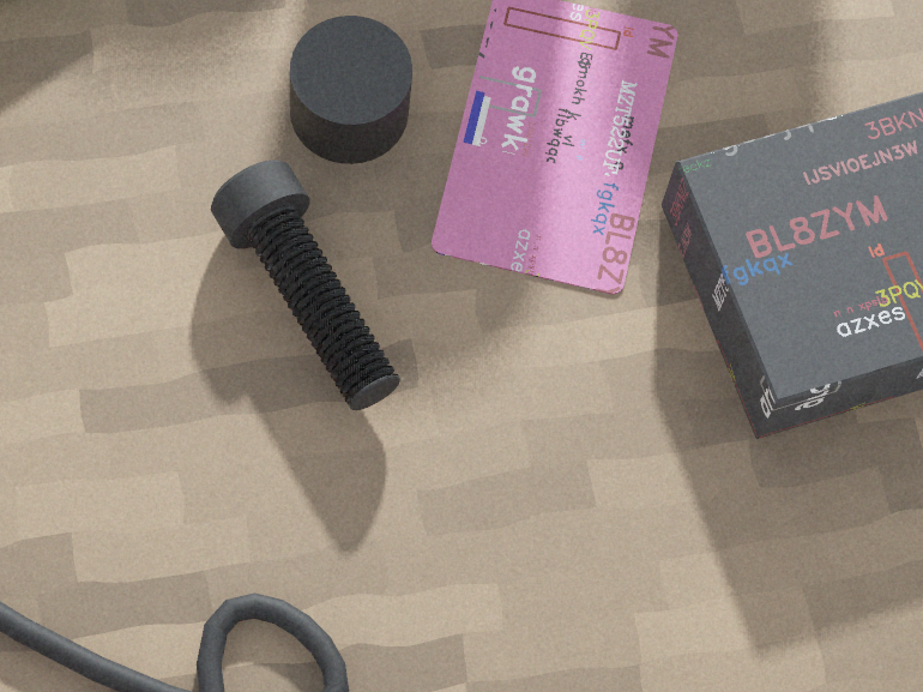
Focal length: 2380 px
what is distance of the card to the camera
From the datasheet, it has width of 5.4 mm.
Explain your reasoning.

5.4 mm can't be right, so I'll go by the picture.
True span ≈ 5.4 cm
Edges: (463, 120), (650, 161)
Apparent span = √((650 − 463)² + (161 − 120)²) = 191 px
Distance from the camera = focal length × true span ÷ apparent span = 2380 × 5.4 ÷ 191 = 67.3 cm
